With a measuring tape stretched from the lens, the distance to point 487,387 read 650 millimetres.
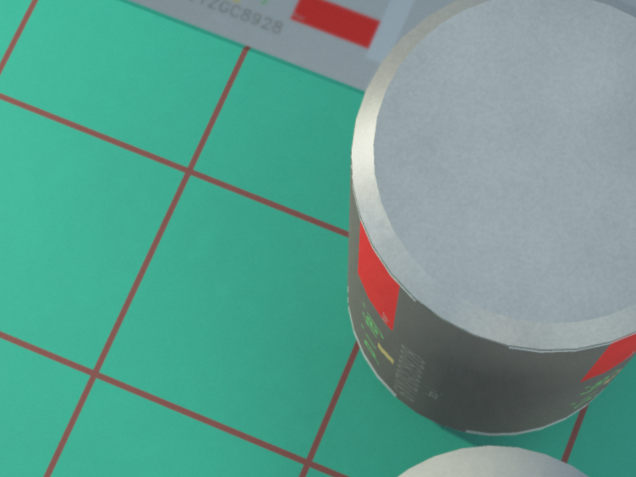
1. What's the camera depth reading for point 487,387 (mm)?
650 millimetres
